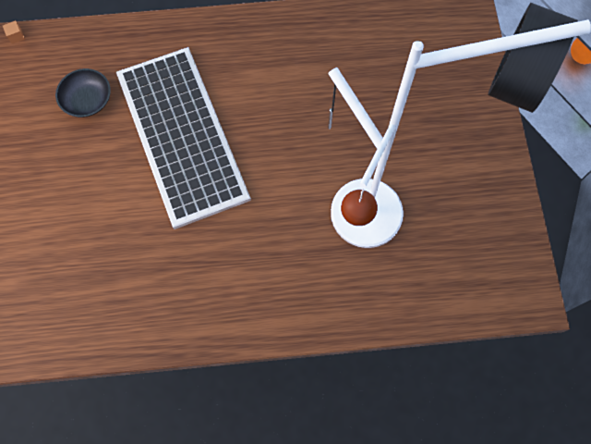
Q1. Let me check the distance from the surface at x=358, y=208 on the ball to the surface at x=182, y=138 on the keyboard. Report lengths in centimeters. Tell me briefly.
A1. Estimated: 44.2 centimeters.

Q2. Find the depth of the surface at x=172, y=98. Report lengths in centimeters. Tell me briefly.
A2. Close to 109.9 centimeters.

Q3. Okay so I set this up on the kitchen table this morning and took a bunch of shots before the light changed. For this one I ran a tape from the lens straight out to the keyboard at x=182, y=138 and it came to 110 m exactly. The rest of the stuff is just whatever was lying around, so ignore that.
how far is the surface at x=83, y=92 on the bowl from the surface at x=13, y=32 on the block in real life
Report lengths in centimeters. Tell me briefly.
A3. 16.5 centimeters or so.

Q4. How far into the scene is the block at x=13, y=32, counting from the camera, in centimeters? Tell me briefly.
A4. Estimated at 113.3 centimeters.

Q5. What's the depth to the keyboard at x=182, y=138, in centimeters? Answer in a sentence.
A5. That 110 m doesn't fit this picture. I'd estimate 107.9 centimeters.

